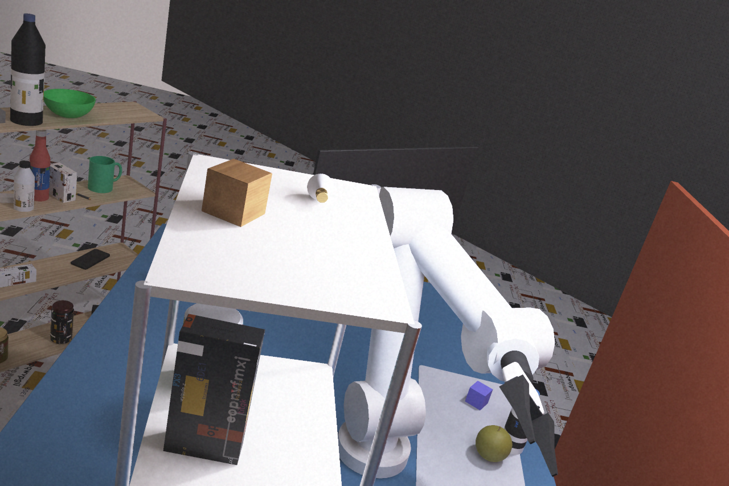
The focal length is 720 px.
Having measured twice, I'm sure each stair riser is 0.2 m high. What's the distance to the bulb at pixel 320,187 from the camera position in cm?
around 83.1cm
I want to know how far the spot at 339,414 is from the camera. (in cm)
around 143.8cm
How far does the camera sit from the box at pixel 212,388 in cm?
around 79.2cm
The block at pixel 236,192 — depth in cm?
around 72.9cm
